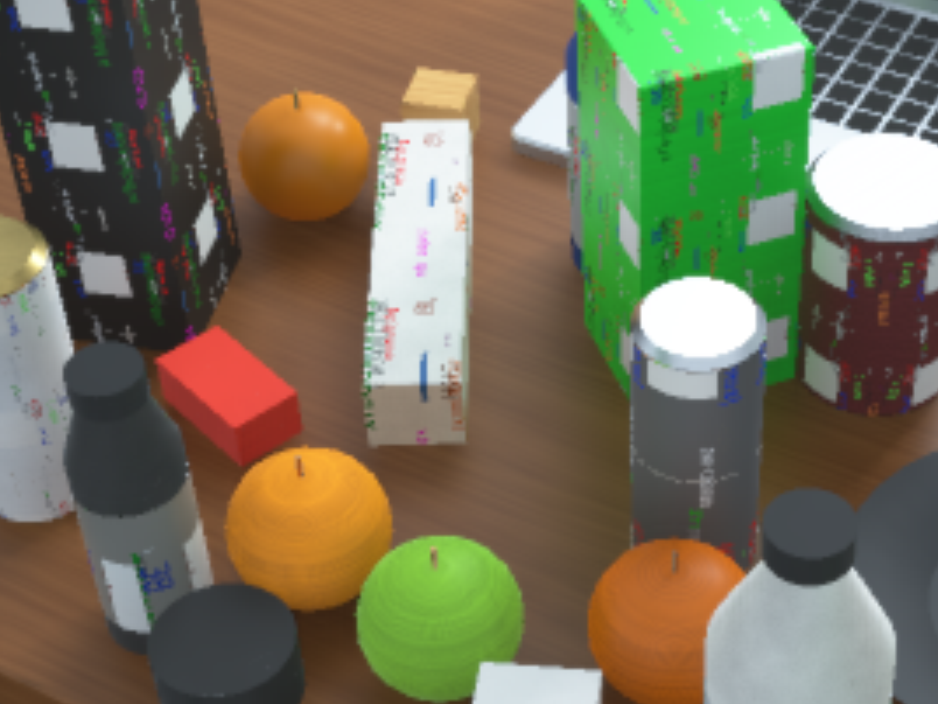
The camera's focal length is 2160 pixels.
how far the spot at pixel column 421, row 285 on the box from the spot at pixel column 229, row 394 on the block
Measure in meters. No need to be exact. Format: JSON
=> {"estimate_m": 0.1}
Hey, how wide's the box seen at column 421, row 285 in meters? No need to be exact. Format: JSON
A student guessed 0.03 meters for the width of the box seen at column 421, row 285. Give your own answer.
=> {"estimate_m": 0.04}
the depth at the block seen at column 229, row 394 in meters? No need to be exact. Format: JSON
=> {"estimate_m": 0.96}
